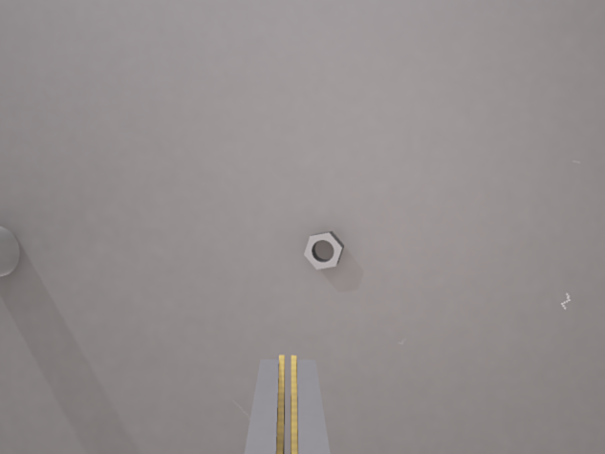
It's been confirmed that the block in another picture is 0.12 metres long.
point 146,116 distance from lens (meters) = 0.297
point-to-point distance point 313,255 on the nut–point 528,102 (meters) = 0.116
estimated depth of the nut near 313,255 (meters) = 0.279
